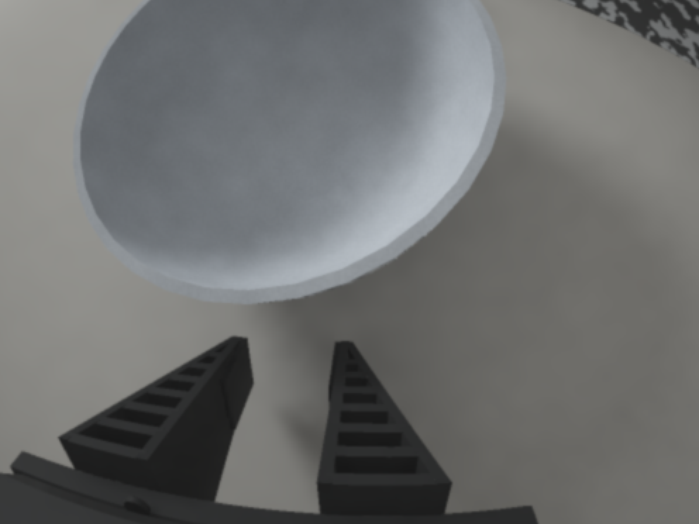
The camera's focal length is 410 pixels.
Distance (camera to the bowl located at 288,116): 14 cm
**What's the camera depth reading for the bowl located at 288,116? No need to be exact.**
14 cm

